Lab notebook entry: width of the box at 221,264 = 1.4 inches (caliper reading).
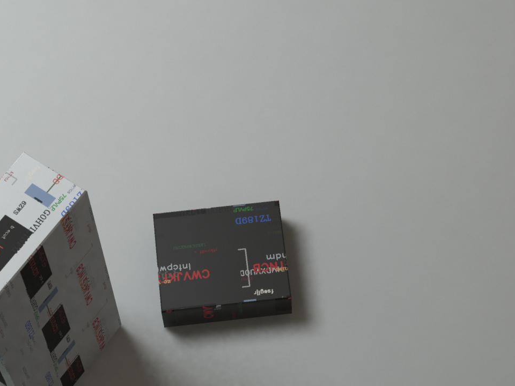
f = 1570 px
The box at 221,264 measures 1.4 inches across.
